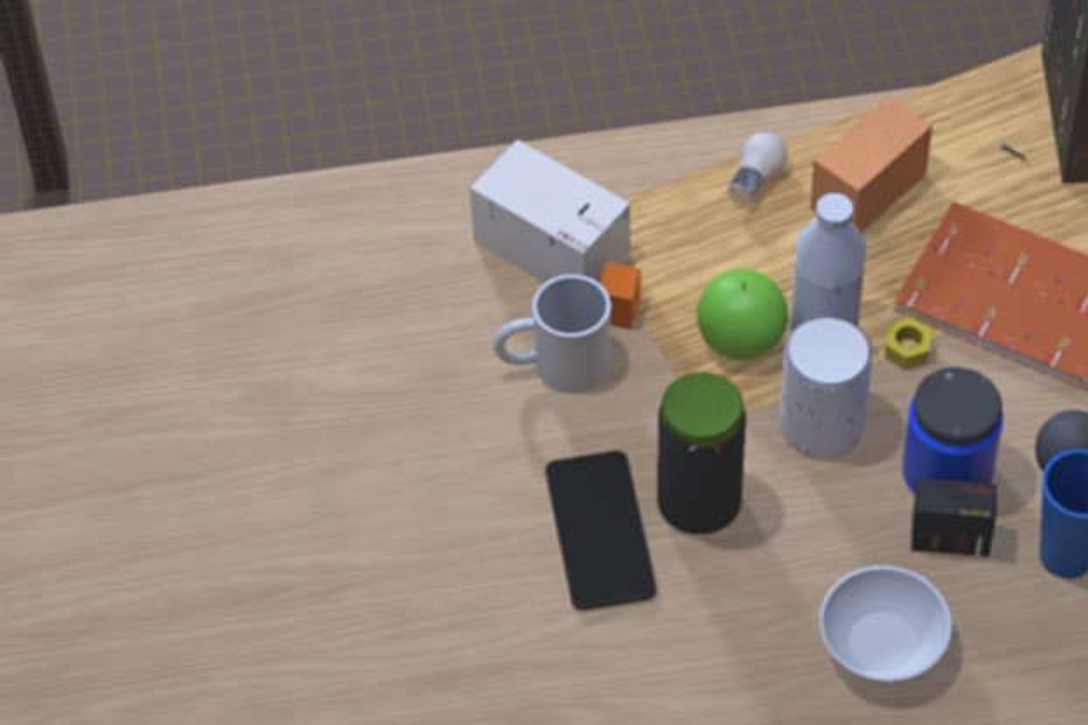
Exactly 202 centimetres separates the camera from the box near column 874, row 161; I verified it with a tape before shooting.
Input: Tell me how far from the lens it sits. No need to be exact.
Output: 202 centimetres
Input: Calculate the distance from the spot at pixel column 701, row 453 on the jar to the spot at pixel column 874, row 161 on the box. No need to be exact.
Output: 31 centimetres
